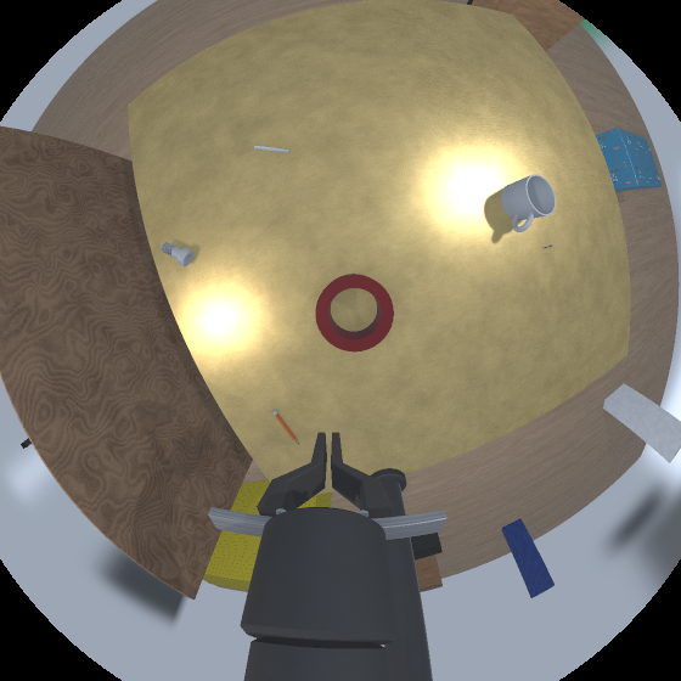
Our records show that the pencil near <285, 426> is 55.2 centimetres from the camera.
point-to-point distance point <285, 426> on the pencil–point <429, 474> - 196.7 centimetres
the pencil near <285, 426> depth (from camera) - 55.2 centimetres
